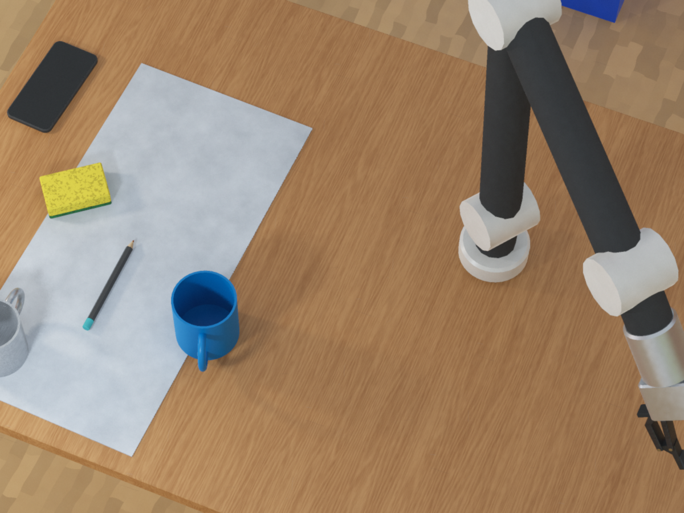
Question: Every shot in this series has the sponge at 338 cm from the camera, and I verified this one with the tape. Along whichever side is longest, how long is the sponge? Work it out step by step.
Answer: Depth = 338.0 cm (given)
Opposite edges: (44, 197), (106, 182)
Size in the image = √((106 - 44)² + (197 - 182)²) = 64 px
Focal length ≈ 1830 px
Real size = depth × size in the image / focal length = 338.0 × 64 / 1830 = 11.8 cm
